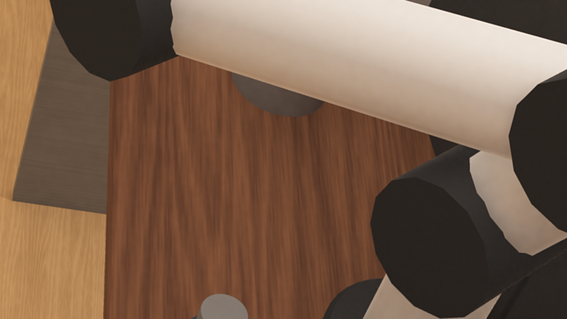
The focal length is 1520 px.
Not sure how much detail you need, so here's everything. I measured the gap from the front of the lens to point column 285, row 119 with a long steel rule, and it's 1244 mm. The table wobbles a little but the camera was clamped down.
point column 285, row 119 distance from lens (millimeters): 1244
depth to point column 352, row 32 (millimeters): 903
